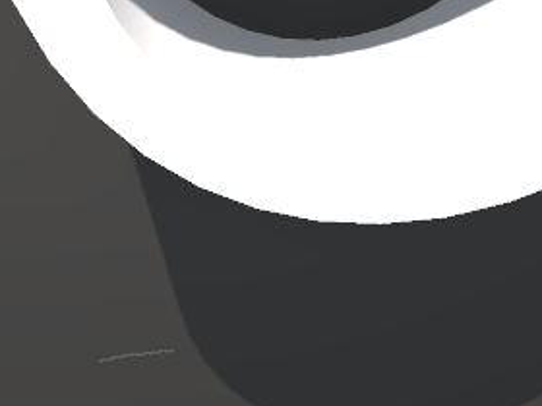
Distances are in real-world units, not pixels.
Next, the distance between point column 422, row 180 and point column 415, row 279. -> 0.073 meters.
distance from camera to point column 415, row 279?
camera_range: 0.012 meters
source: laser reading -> 0.012 meters can't be right. It looks like about 0.167 meters.
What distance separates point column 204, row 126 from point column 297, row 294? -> 0.083 meters.
